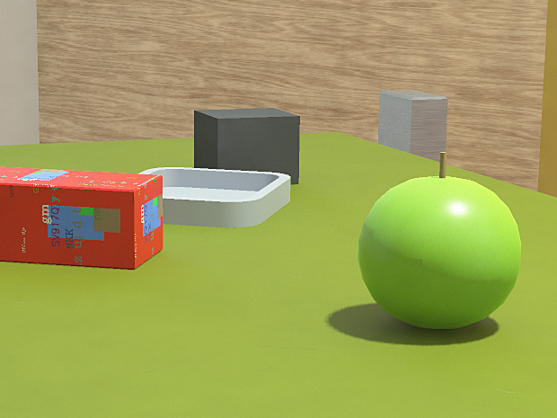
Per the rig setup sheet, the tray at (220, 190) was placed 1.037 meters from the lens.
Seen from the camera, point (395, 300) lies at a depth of 0.664 meters.
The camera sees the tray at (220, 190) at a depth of 1.037 meters.
